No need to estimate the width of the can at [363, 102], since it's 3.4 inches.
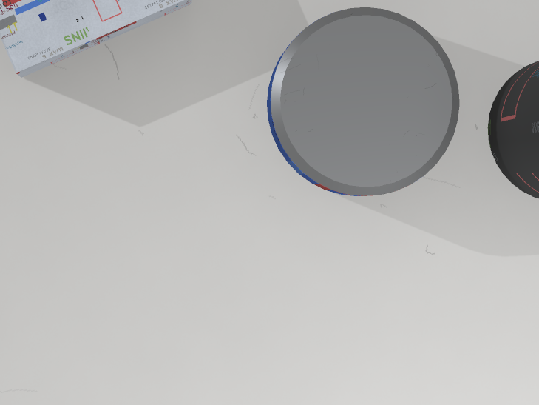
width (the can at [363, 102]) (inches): 3.4
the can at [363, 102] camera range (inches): 28.3
